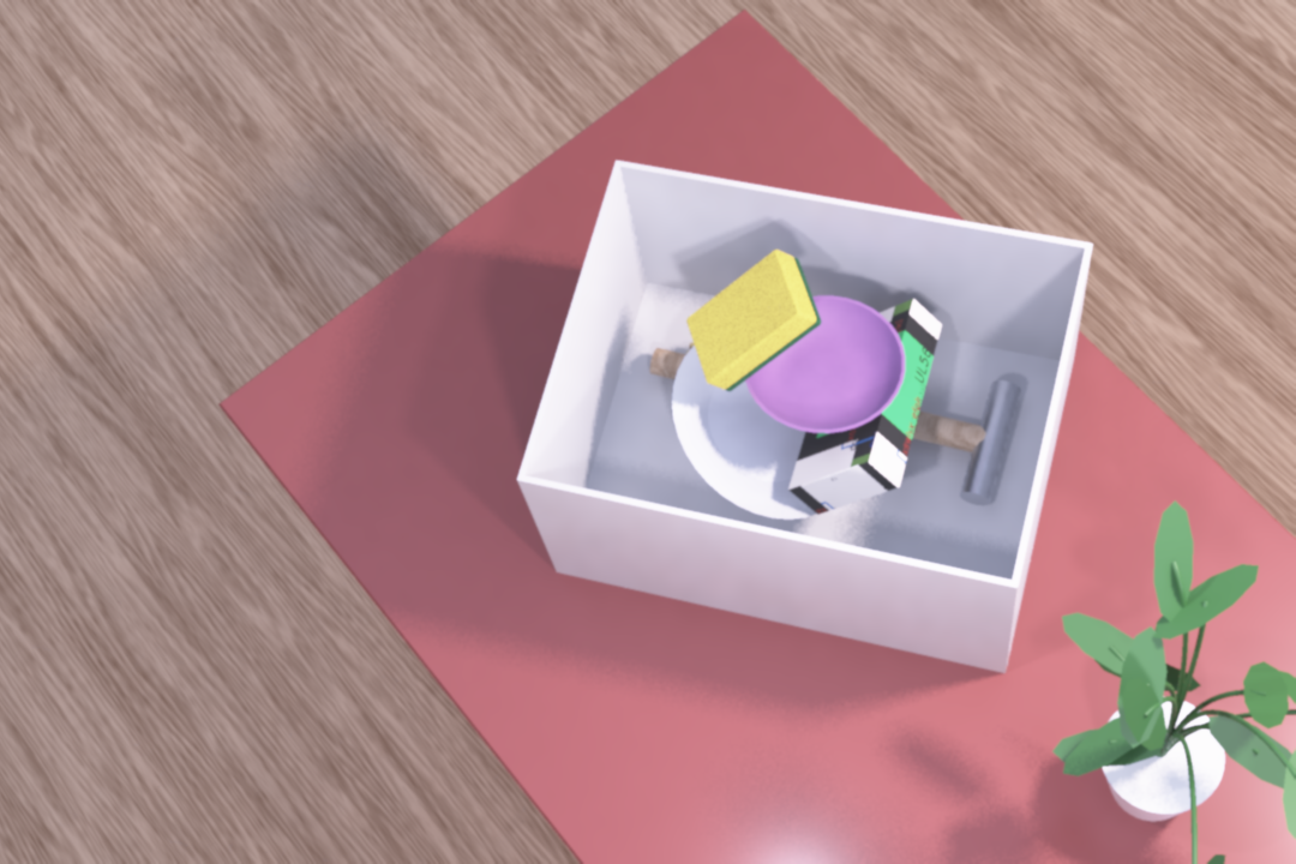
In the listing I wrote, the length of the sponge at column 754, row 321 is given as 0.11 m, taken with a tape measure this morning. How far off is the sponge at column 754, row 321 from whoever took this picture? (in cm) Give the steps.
Physical span = 11.0 cm (as stated)
Endpoints: (700, 360), (805, 281)
Apparent span = √((805 - 700)² + (360 - 281)²) = 131 px
Focal length ≈ 2190 px
Distance = focal length × physical span / apparent span = 2190 × 11.0 / 131 = 183.9 cm
